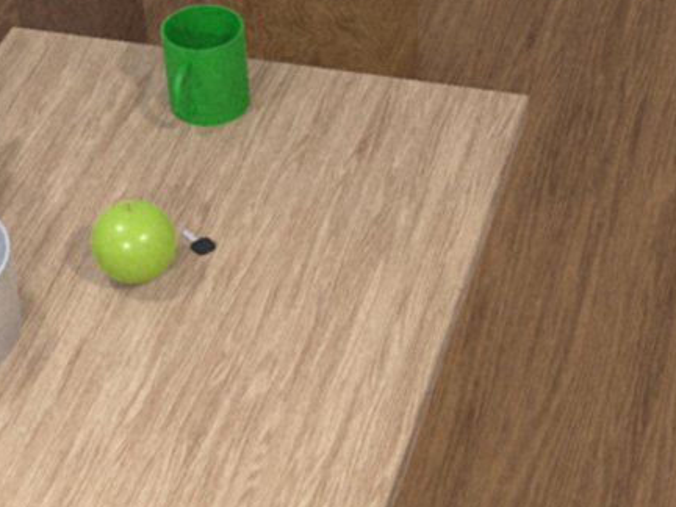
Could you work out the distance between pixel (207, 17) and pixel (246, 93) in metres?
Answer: about 0.09 m
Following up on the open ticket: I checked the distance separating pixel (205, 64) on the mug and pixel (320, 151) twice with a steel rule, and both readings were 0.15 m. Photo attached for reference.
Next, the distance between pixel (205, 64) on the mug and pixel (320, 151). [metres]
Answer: 0.15 m
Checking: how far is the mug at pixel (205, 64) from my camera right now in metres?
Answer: about 2.05 m
